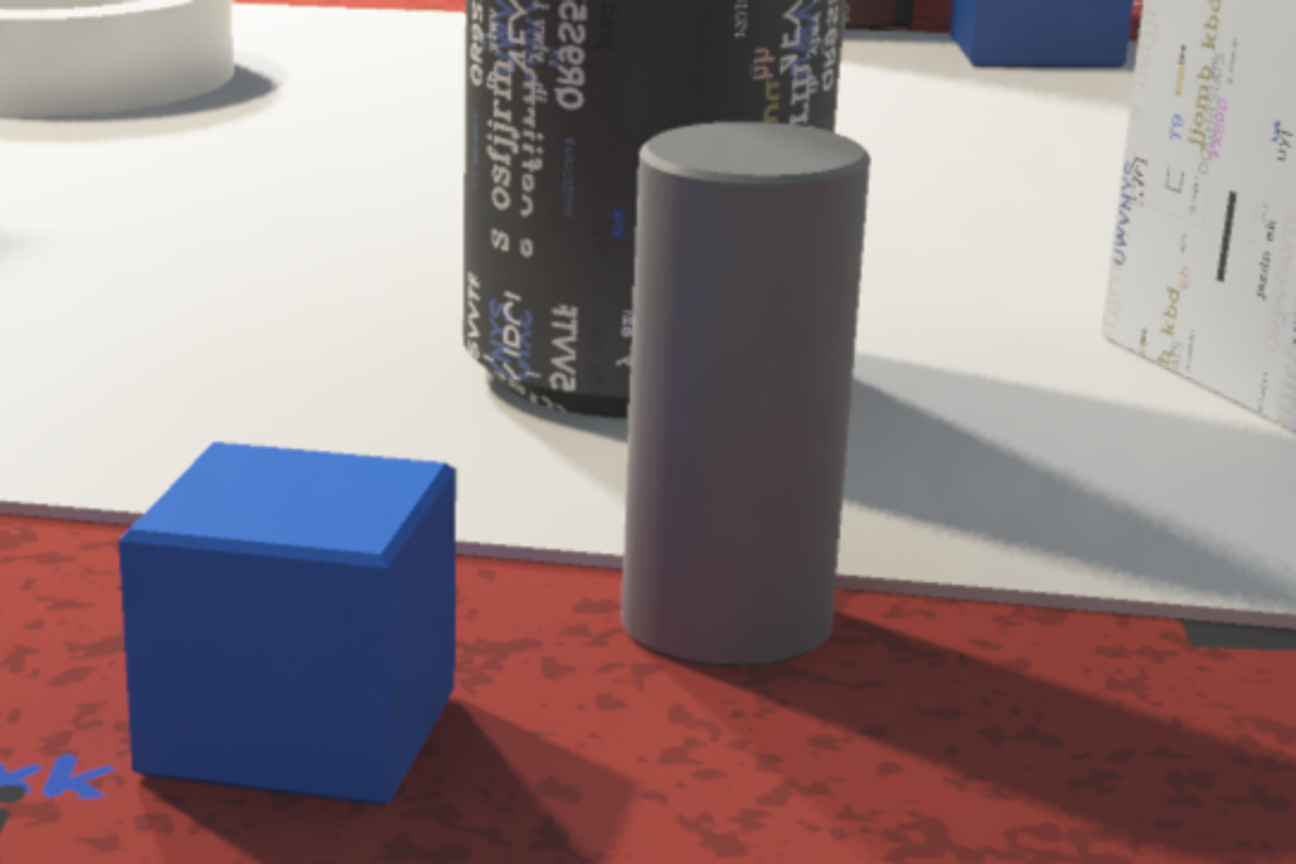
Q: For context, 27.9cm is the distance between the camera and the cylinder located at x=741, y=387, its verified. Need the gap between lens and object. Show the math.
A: Distance from the camera = 27.9 cm, as given
There's nothing to calculate: the depth is 27.9 cm.
